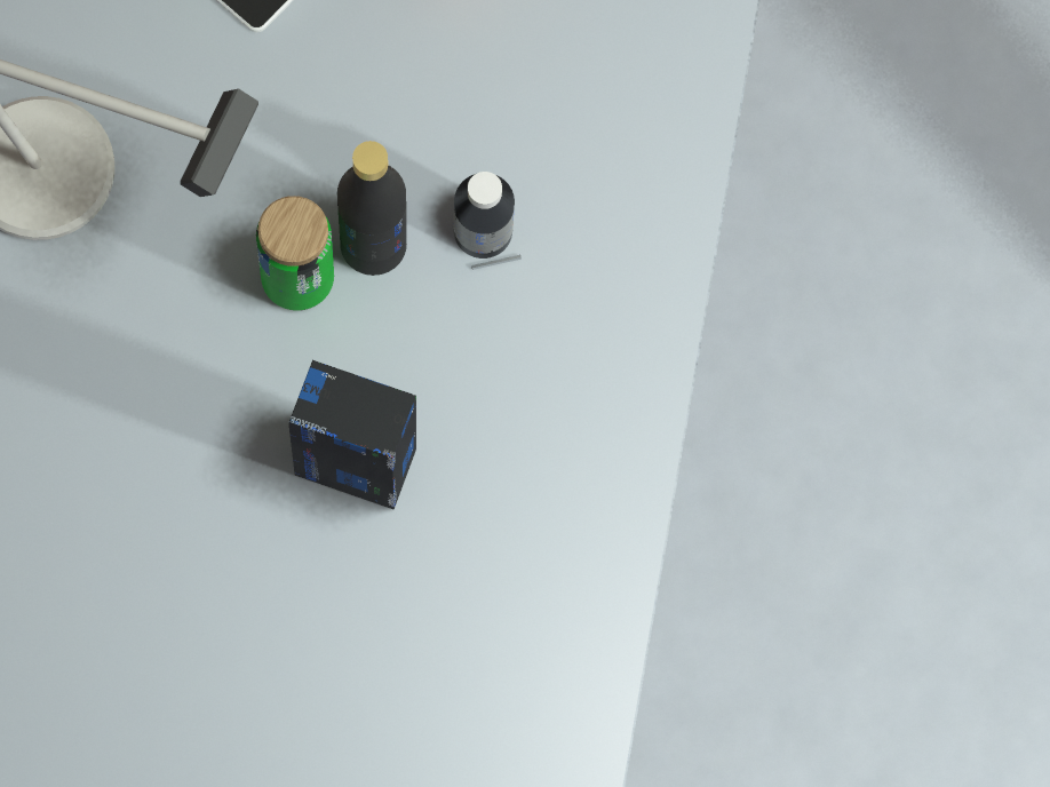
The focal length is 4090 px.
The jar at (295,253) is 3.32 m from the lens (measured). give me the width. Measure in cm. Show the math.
Depth ≈ 332.0 cm (your figure)
Edges: (258, 255), (332, 250)
Size in the image = √((332 - 258)² + (255 - 250)²) = 74 px
Physical size = depth · size in the image / focal length = 332.0 · 74 / 4090 = 6.0 cm
